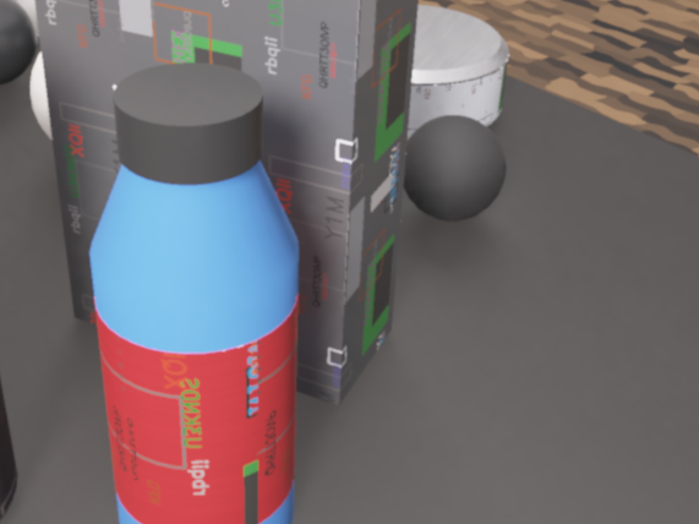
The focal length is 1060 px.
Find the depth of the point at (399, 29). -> The depth is 11 inches.
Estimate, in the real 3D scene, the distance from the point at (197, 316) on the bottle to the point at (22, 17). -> Just about 12.1 inches.
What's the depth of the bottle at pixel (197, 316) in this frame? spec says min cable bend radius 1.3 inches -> That's 8.5 inches.
